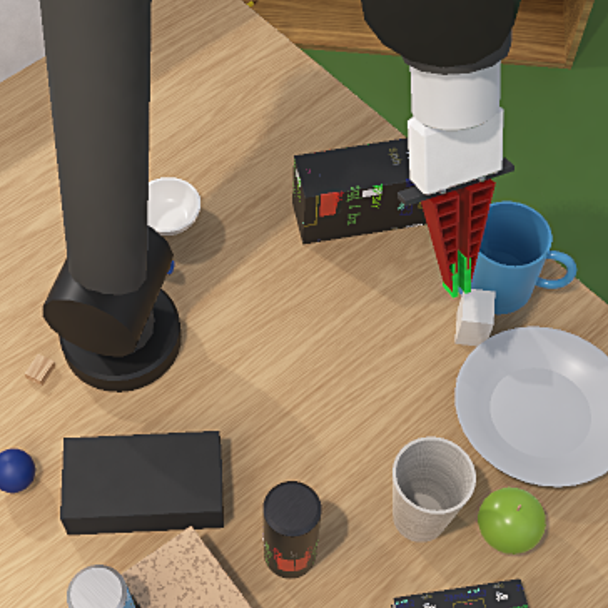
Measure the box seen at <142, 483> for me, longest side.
roughly 15.9 cm

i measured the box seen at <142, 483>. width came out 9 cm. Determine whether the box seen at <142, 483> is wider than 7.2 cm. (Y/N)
Y

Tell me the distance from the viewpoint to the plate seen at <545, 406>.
roughly 107.2 cm

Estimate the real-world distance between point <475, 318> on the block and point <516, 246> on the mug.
roughly 12.3 cm

